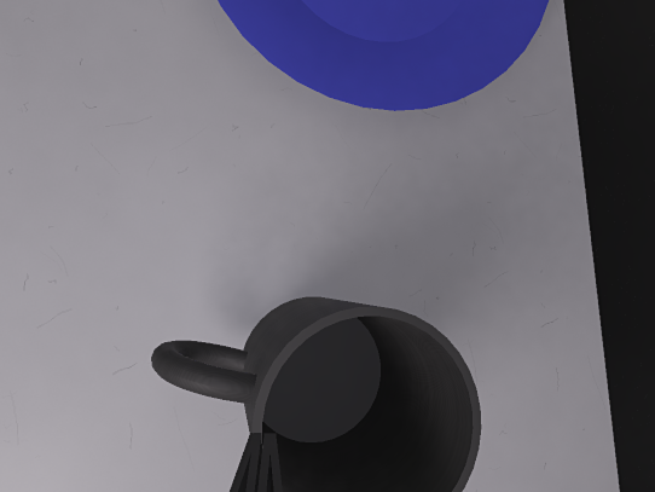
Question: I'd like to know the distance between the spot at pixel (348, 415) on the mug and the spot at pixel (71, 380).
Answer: 13.3 cm

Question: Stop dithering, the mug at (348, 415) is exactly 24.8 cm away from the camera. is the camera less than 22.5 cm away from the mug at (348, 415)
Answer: no

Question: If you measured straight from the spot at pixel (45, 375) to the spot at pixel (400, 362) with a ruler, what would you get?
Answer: 16.2 cm

